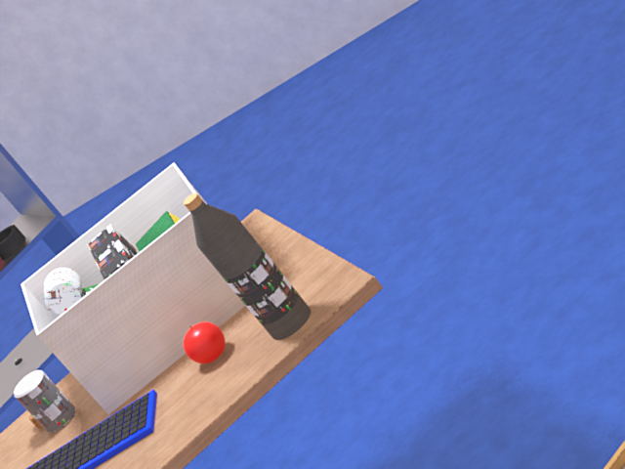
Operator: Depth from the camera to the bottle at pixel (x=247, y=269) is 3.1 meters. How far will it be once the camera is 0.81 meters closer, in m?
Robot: That comes to 2.29 meters.
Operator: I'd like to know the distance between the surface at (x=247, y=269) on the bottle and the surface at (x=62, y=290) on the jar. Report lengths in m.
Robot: It comes to 0.51 meters.
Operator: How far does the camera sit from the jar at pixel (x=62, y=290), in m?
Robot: 3.42 meters from the camera.
